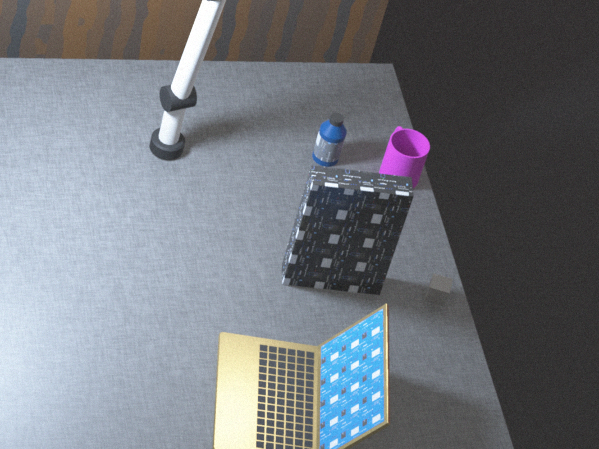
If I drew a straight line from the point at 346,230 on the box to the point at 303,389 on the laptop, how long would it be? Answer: 0.34 metres
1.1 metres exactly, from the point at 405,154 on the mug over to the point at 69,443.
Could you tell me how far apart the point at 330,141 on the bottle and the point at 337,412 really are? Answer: 0.72 metres
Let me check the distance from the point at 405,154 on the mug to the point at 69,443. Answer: 1.1 metres
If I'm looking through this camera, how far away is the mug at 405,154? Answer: 5.21 metres
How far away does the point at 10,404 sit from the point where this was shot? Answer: 4.56 metres
